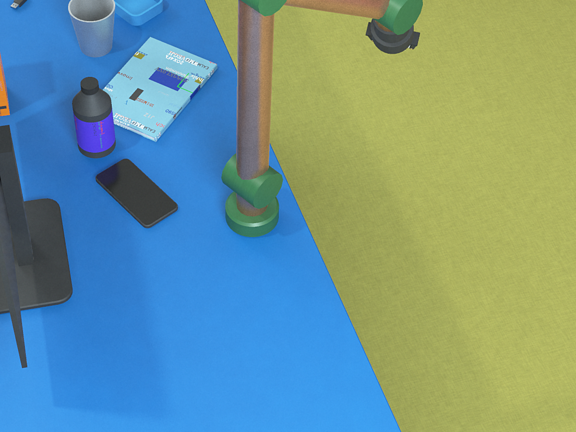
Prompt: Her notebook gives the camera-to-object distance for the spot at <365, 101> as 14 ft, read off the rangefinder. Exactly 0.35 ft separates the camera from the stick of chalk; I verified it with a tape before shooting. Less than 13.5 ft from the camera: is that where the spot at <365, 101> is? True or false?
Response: False

